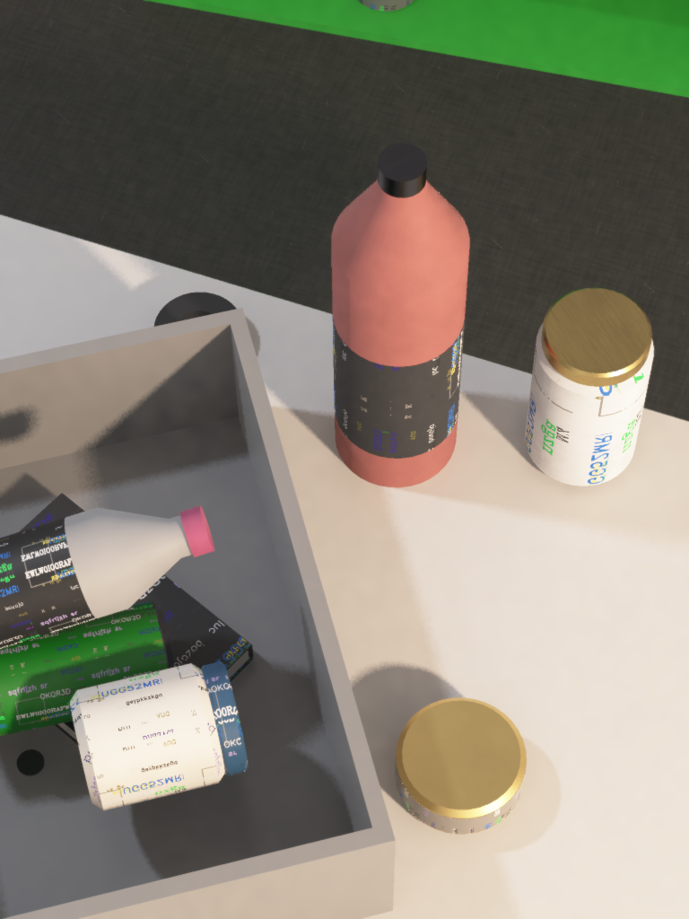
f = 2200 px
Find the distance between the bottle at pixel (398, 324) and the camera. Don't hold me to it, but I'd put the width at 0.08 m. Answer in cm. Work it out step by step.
Actual size ≈ 8.5 cm
Endpoints: (333, 315), (464, 315)
Size in the image = 464 - 333 = 131 px
Distance = focal length · actual size / size in the image = 2200 · 8.5 / 131 = 142.7 cm
